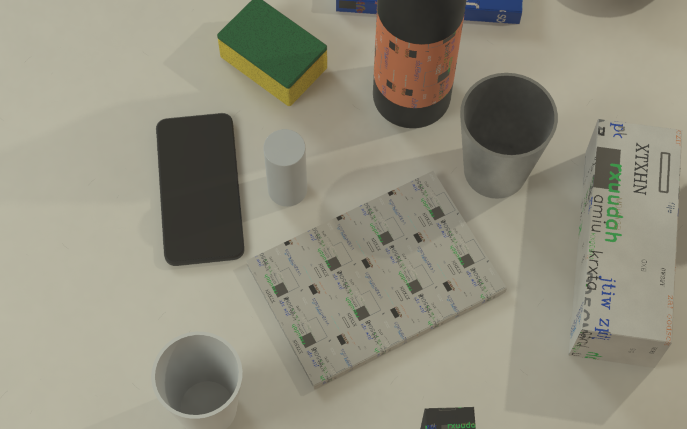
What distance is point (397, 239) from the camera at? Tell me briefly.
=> 47 in, roughly.
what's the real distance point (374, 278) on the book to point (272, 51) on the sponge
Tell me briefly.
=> I get 10 in.
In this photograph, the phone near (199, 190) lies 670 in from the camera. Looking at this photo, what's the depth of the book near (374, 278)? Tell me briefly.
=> About 47 in from the camera.
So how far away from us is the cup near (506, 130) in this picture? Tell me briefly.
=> Depth: 48 in.
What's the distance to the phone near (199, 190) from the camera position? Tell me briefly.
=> I think there's been a mix-up: it looks like 48 in, not 670 in.
